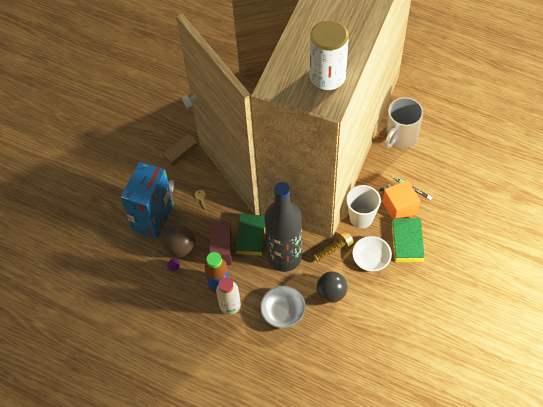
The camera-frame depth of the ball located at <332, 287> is 1.85 metres.
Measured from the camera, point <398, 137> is 2.05 metres away.
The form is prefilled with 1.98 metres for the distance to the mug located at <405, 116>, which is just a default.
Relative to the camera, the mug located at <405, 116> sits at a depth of 2.1 metres.
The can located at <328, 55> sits 1.52 metres from the camera.
